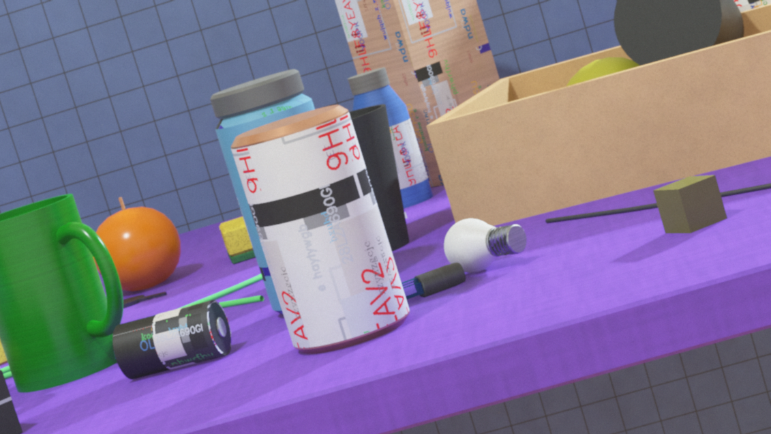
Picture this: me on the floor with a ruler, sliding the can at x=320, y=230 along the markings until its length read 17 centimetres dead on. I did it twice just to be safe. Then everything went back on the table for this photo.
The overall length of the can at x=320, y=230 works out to 17 centimetres.
